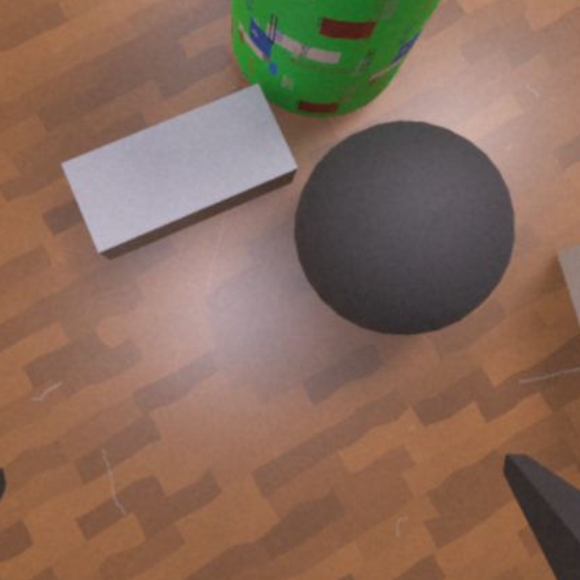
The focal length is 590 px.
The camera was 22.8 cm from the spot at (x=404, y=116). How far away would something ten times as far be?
228 cm
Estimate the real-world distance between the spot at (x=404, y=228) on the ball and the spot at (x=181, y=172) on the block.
8.2 cm
